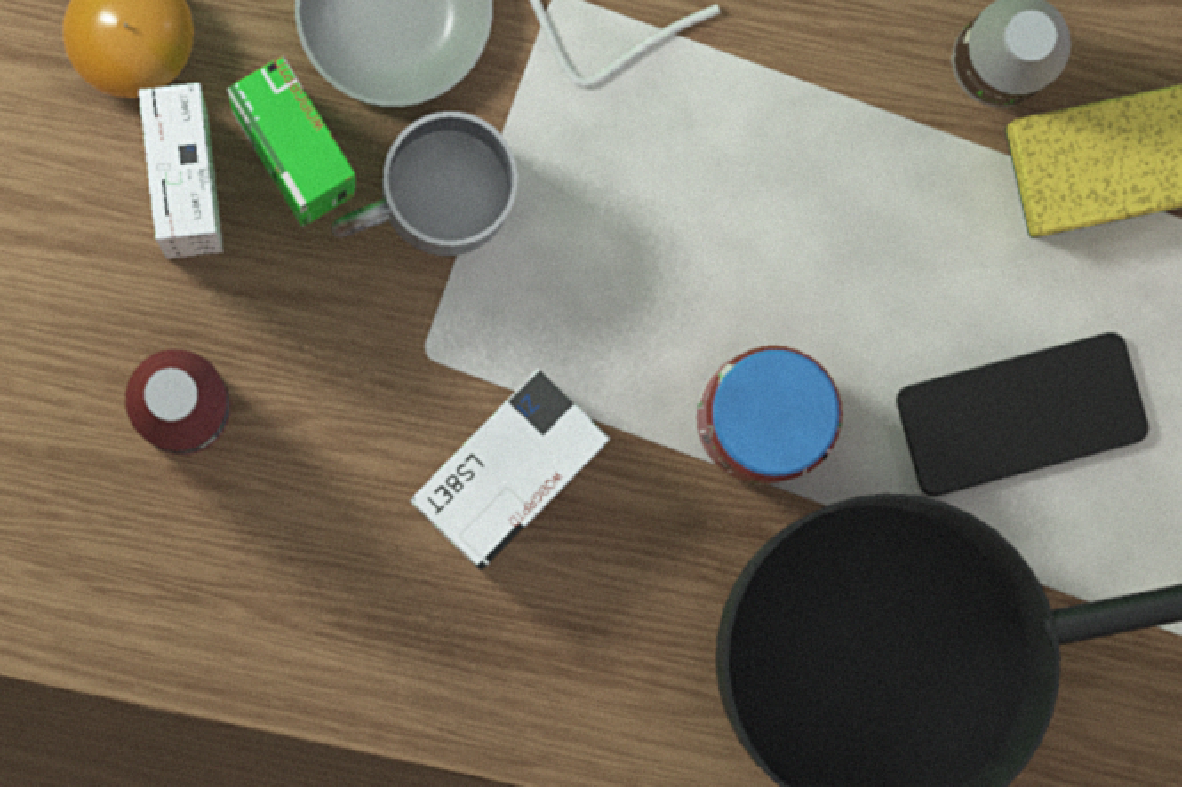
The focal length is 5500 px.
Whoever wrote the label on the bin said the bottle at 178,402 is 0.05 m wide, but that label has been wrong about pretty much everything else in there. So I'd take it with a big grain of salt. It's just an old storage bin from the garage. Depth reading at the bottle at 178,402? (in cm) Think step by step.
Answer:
Real size ~ 6.4 cm
Edges: (140, 364), (215, 439)
Size in the image = sqrt((215 - 140)**2 + (439 - 364)**2) = 106 px
Depth = focal length * real size / size in the image = 5500 * 6.4 / 106 = 332.1 cm
